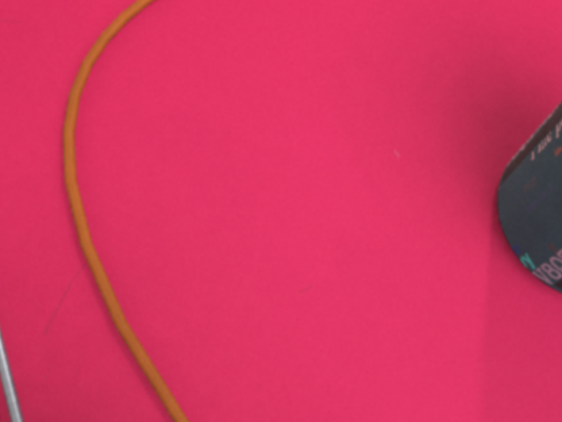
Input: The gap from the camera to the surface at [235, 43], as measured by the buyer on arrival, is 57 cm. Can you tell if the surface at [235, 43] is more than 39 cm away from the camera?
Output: yes
